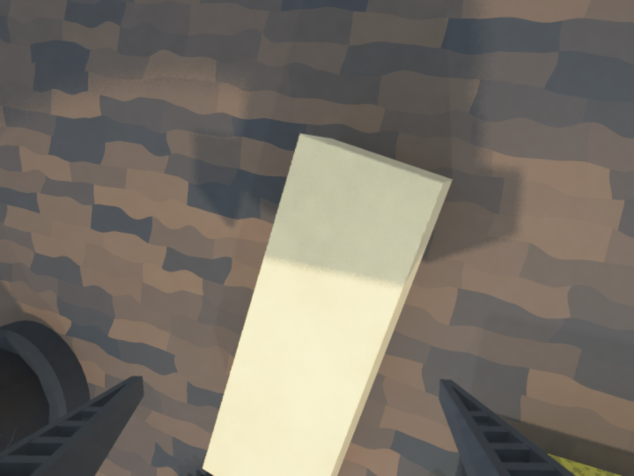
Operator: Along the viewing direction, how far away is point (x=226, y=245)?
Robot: 0.235m
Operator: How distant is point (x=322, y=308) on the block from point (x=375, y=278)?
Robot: 0.025m
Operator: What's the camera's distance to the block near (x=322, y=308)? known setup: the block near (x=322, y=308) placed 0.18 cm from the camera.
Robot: It looks closer to 0.179m, so I'd double-check that 0.18 cm.
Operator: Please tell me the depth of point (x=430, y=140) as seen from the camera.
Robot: 0.192m
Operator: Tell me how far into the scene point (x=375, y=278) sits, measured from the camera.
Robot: 0.17m
